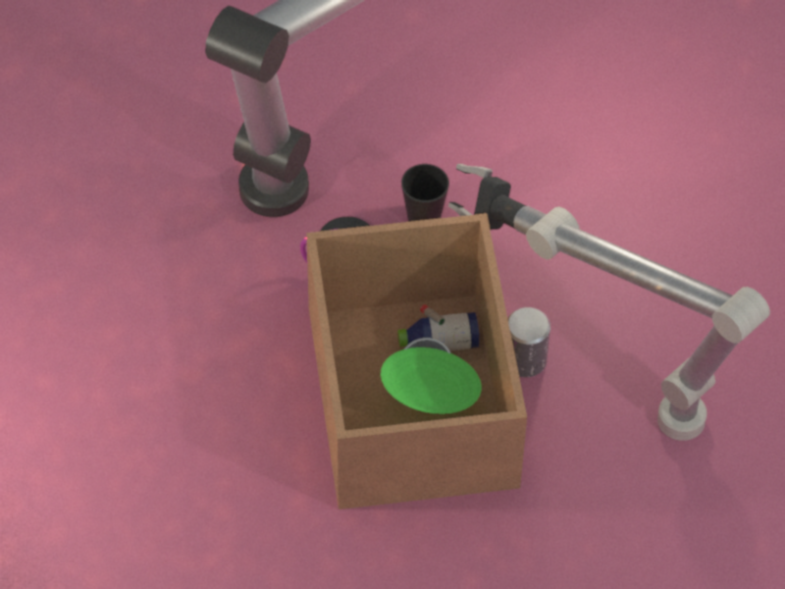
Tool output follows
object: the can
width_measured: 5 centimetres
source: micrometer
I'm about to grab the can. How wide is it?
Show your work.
Actual size ≈ 5.0 cm, as given
There's nothing to calculate: the width is 5.0 cm.
